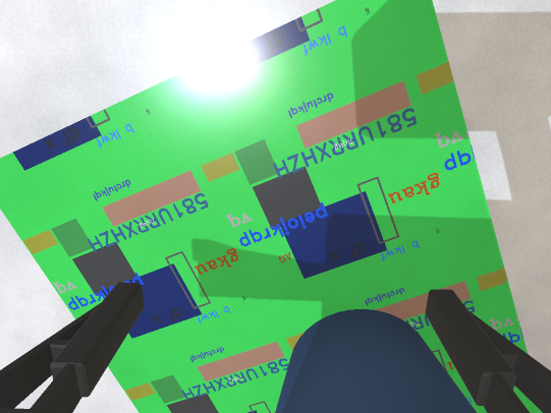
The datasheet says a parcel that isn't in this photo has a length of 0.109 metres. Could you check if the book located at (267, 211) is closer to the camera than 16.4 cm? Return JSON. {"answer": true}
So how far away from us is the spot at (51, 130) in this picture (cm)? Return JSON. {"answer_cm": 16}
